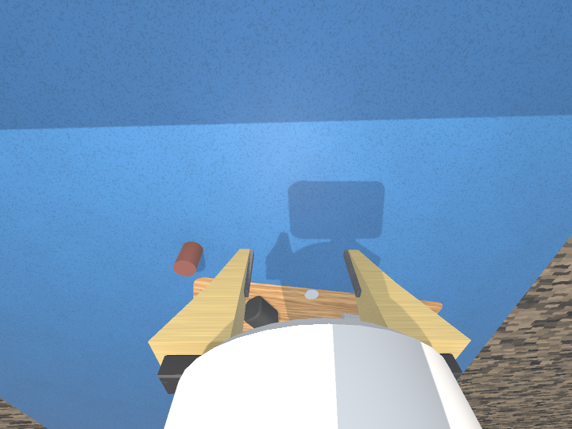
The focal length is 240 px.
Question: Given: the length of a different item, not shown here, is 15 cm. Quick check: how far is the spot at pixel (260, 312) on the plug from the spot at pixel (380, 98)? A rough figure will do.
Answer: 28 cm.

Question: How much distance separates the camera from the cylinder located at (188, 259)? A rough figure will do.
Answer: 27 cm.

